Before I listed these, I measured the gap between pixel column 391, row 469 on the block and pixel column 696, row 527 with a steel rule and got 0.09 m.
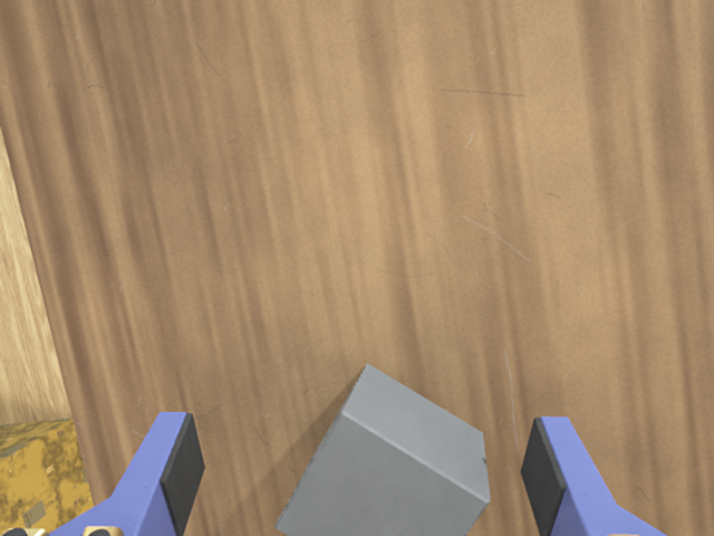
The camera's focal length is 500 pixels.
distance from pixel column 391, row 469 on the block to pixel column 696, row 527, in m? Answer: 0.09 m.
